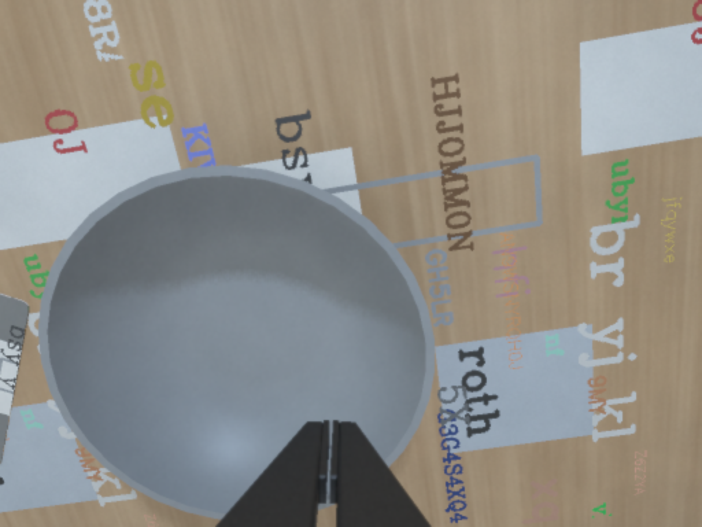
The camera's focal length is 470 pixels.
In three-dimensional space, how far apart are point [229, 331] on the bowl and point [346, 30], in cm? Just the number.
12.1
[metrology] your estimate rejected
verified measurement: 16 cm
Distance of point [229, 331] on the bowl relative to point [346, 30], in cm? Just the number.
16
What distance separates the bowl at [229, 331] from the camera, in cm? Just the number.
25.1
